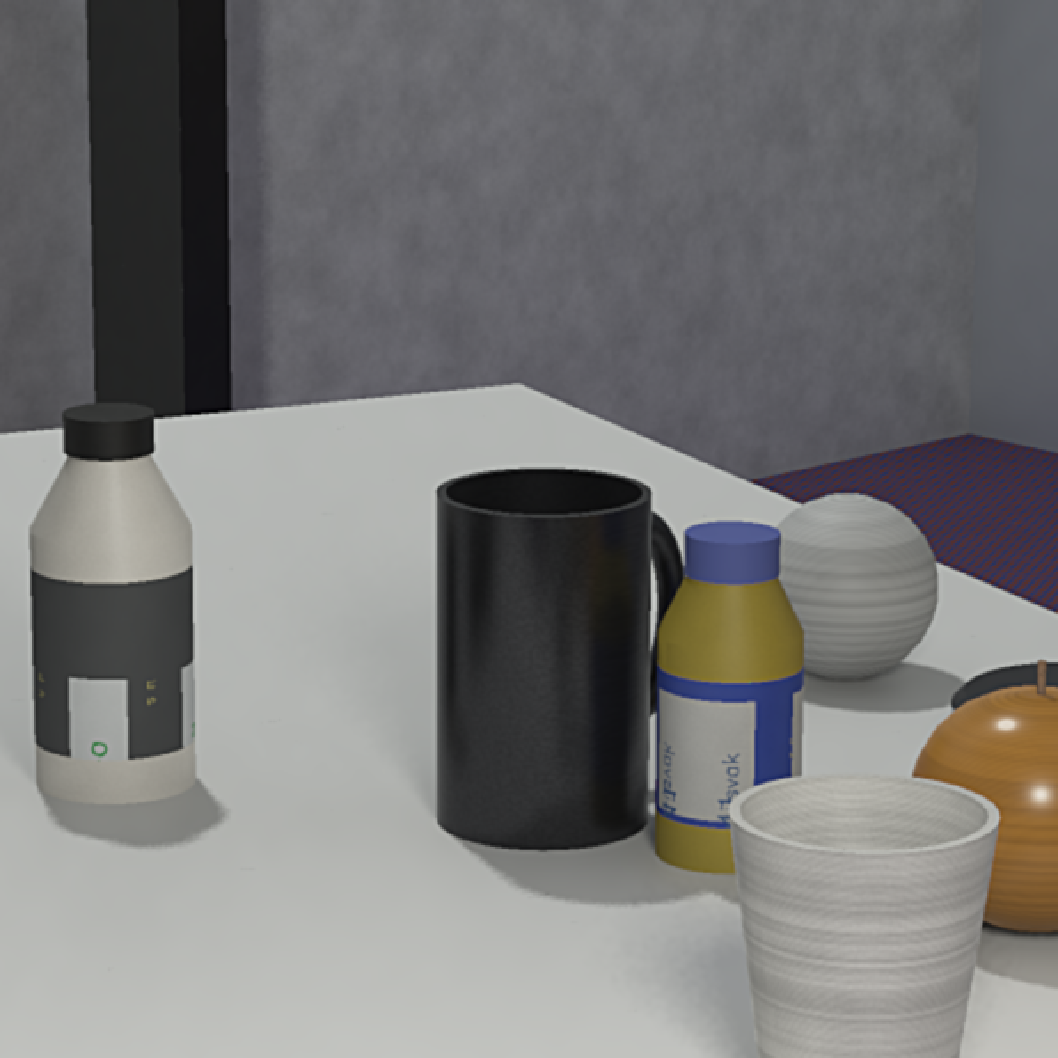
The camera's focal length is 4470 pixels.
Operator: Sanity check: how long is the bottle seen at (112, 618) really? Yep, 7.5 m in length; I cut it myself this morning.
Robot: 7.5 m can't be right. It looks like about 0.131 m.
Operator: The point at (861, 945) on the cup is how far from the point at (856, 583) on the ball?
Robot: ~0.434 m.
